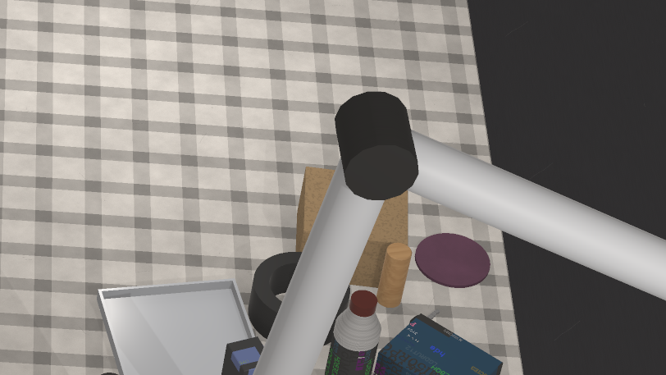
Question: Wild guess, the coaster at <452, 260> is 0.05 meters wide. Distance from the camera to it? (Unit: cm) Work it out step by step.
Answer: Actual size ≈ 9.1 cm
Endpoints: (415, 253), (489, 267)
Size in pixels = √((489 - 415)² + (267 - 253)²) = 75 px
Focal length ≈ 3010 px
Depth = focal length · actual size / size in pixels = 3010 · 9.1 / 75 = 365.2 cm
